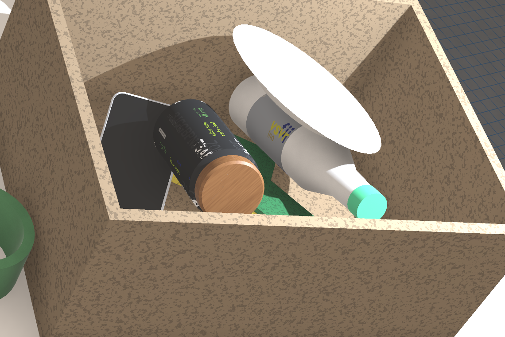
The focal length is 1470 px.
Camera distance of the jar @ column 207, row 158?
47.2 in.
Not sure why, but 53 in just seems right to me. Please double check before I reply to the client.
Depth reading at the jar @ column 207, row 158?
47.2 in.
